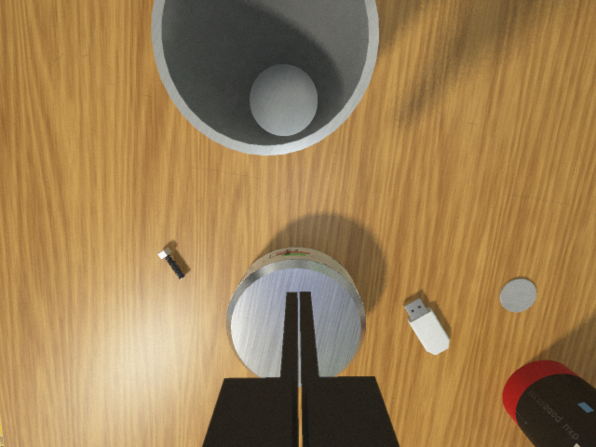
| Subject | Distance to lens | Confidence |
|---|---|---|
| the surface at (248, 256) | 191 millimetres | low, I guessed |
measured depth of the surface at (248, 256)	215 millimetres
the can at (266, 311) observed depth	184 millimetres
